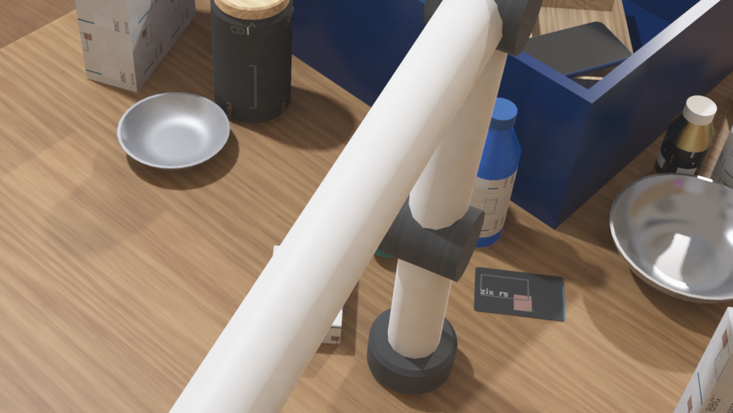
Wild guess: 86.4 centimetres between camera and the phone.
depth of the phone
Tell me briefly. In camera coordinates, the phone has a depth of 119.6 centimetres.
